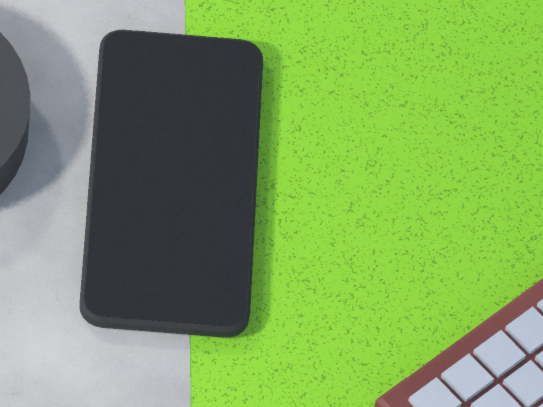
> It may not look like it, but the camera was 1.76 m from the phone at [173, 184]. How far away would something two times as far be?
That comes to 3.52 m.
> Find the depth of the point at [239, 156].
1.77 m from the camera.
